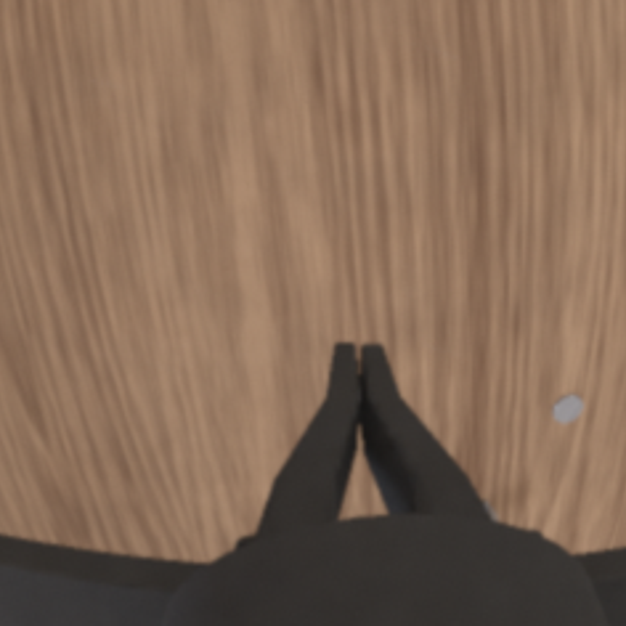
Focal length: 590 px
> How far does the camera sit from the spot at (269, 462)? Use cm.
Roughly 34.8 cm.
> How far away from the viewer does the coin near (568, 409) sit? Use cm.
Roughly 32.4 cm.
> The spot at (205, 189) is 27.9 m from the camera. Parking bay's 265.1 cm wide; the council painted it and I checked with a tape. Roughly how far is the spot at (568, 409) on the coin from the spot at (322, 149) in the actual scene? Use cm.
Roughly 20.7 cm.
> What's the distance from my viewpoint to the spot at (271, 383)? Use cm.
Roughly 32.4 cm.
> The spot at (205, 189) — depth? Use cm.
That 27.9 m doesn't fit this picture. I'd estimate 27.9 cm.
